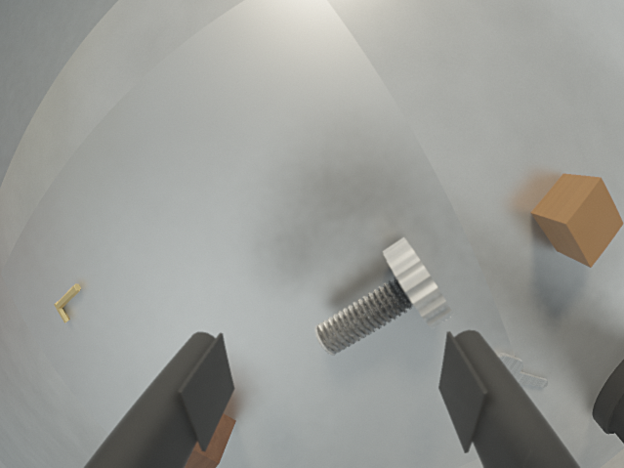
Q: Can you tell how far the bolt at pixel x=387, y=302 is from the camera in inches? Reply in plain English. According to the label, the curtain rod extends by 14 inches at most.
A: The z-distance from the camera to the bolt at pixel x=387, y=302 is 4.6 inches.
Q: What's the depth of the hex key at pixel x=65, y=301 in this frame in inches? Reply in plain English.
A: Seen from the camera, the hex key at pixel x=65, y=301 lies at a depth of 6.5 inches.
